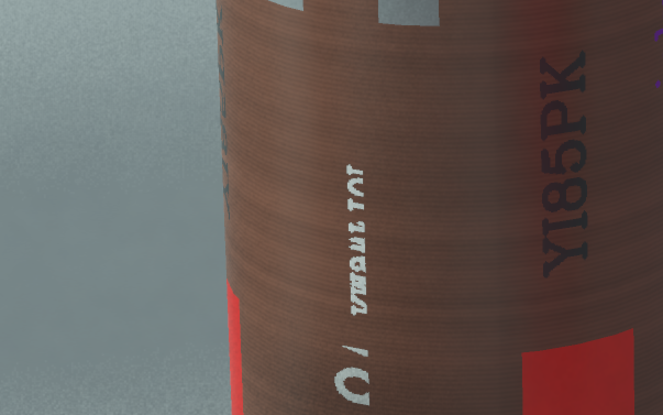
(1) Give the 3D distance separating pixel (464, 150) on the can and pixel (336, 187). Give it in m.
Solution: About 0.019m
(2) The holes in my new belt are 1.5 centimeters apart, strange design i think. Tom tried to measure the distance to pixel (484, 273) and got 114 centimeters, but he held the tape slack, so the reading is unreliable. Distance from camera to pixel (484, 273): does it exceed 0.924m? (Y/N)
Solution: N
